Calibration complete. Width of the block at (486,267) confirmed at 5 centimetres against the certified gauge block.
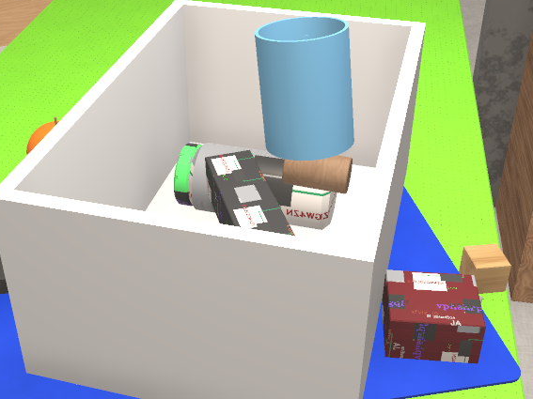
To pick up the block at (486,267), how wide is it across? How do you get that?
Actual size: about 5.0 cm (your figure)
There's nothing to calculate: the width is 5.0 cm.
